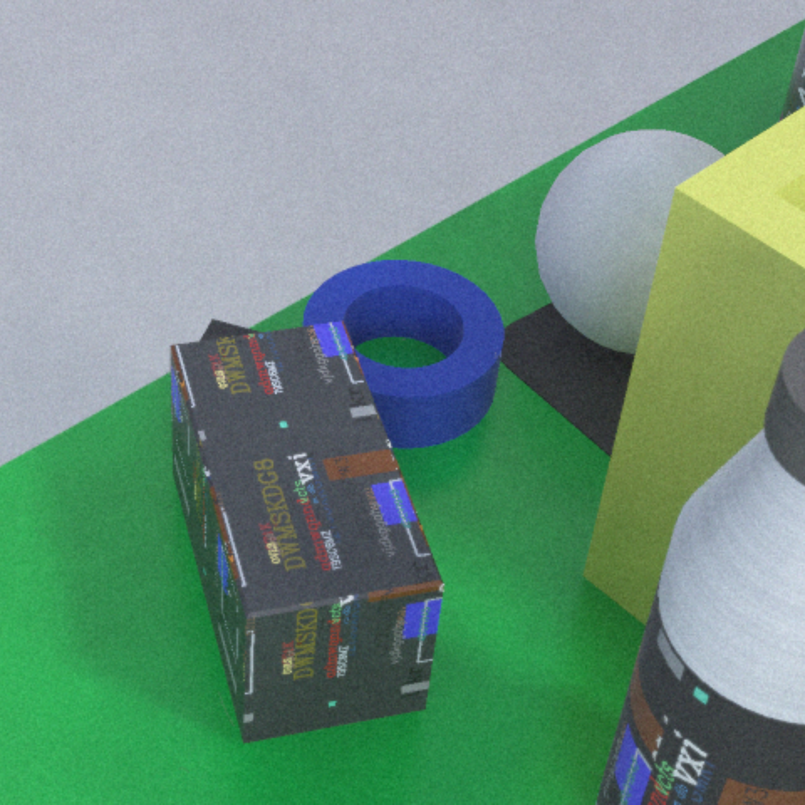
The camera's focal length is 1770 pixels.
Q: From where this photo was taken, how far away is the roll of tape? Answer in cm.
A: approx. 48.1 cm
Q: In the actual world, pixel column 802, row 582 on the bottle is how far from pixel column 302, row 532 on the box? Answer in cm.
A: approx. 12.3 cm
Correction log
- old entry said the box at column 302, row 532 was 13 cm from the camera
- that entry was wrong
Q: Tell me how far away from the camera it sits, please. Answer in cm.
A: approx. 37.6 cm
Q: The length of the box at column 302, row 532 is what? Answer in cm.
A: approx. 9.3 cm
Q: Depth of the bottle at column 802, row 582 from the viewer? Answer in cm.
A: approx. 28.4 cm
